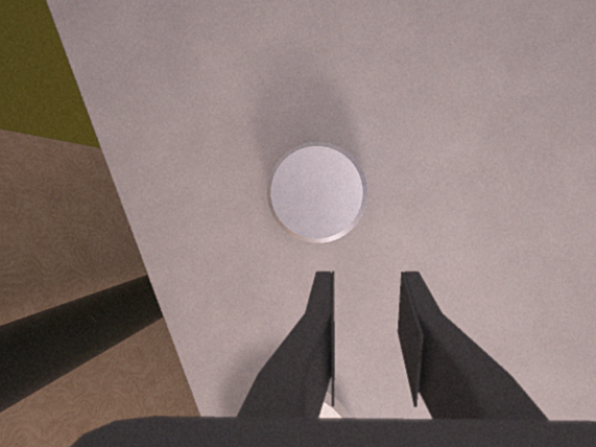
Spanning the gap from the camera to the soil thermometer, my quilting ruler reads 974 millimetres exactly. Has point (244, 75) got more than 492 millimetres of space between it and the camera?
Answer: no
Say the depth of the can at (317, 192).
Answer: 384 millimetres
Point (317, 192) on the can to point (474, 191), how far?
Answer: 139 millimetres
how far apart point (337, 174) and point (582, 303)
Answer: 241 millimetres
